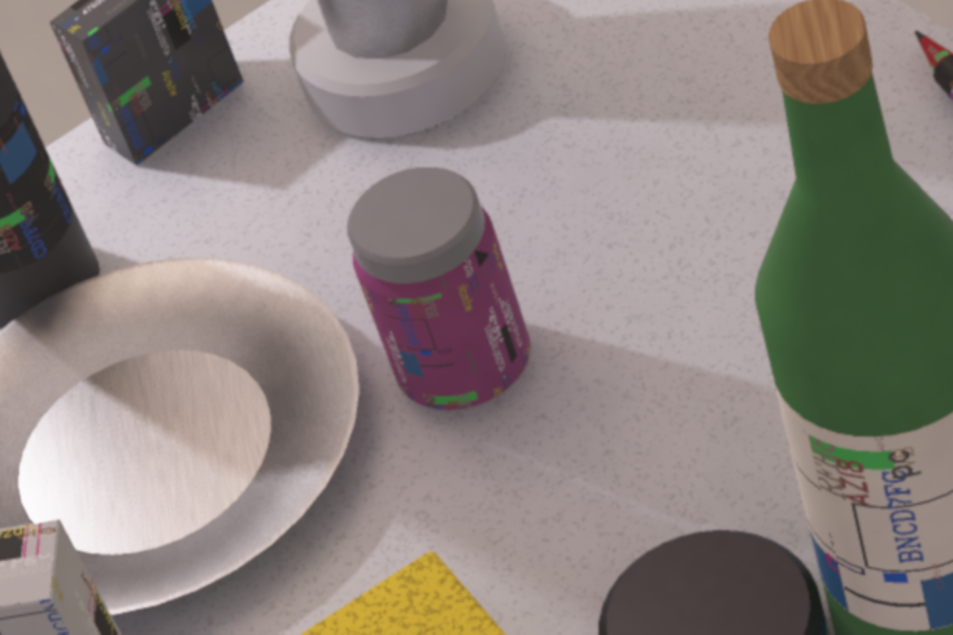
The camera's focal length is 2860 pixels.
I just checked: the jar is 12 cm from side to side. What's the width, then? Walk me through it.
Actual size = 12.0 cm (given)
So the width is 12.0 cm.
